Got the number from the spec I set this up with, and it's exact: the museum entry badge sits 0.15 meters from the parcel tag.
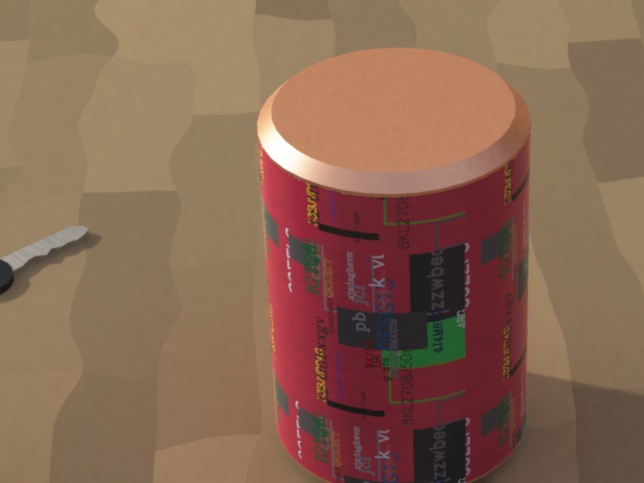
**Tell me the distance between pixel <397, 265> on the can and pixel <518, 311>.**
I get 0.05 meters.

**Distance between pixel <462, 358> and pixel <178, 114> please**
Roughly 0.24 meters.

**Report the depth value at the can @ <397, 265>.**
Its depth is about 0.59 meters.

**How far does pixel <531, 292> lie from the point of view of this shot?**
It's about 0.72 meters away.

